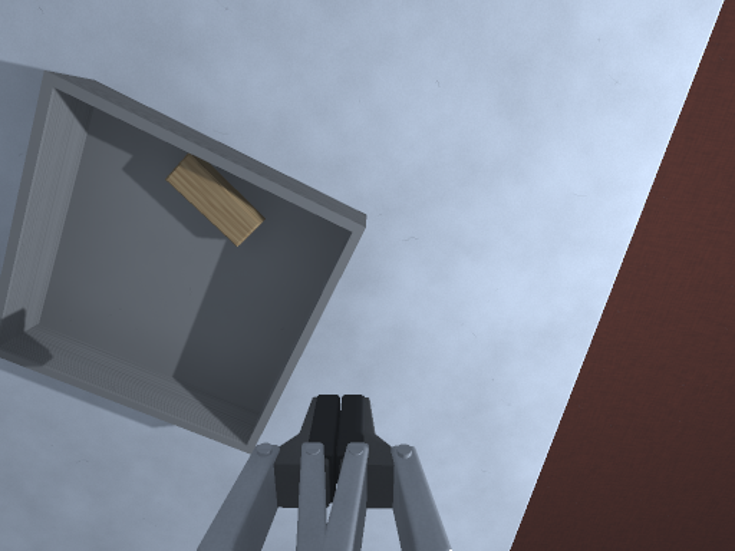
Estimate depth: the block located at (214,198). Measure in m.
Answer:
0.205
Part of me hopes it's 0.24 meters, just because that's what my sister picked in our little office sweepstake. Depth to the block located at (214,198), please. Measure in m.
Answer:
0.205
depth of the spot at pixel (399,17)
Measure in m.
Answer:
0.192
